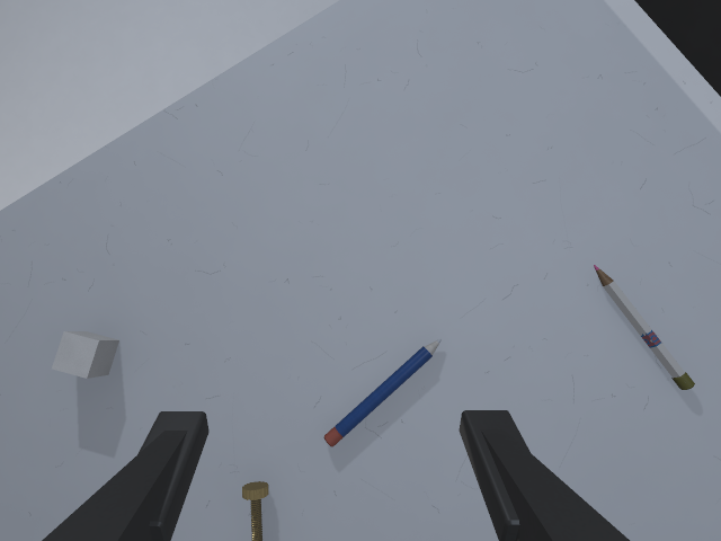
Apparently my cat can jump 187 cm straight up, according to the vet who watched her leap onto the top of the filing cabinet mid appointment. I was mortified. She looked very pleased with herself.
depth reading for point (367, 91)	36.8 cm.
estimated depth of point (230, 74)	36.8 cm.
